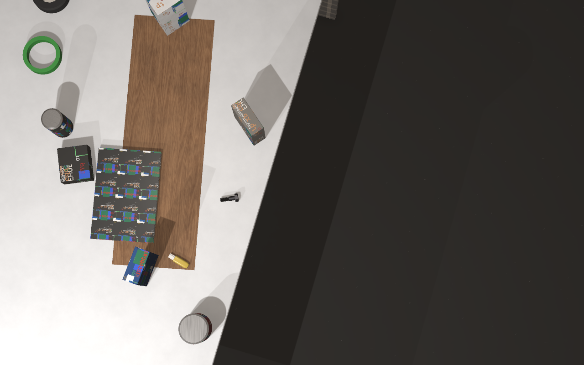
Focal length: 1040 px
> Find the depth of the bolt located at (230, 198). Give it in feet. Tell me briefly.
8.7 ft, roughly.
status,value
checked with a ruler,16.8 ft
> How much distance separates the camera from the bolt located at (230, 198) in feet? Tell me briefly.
It's 16.8 ft, as stated.
